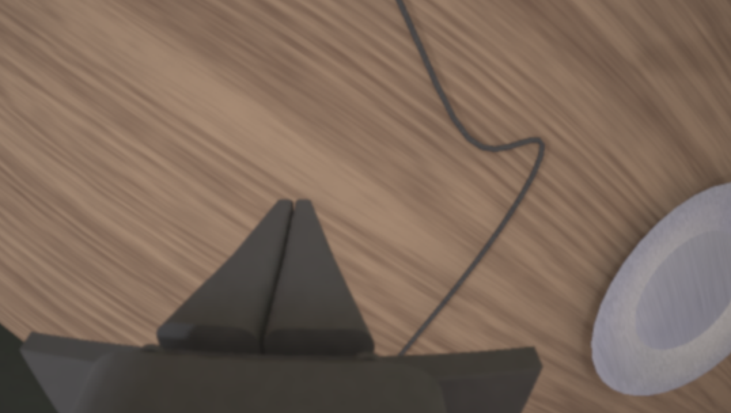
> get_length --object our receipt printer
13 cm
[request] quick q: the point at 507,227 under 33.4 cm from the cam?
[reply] yes
